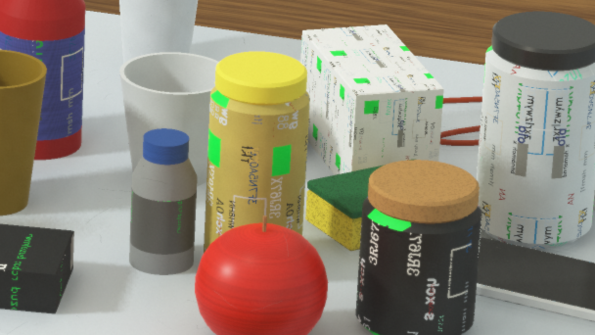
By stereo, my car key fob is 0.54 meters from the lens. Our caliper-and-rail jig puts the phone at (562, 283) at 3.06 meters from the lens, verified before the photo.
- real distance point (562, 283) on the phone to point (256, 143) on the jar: 0.27 meters
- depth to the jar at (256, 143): 3 meters
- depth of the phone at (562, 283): 3.06 meters
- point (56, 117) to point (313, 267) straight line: 0.41 meters
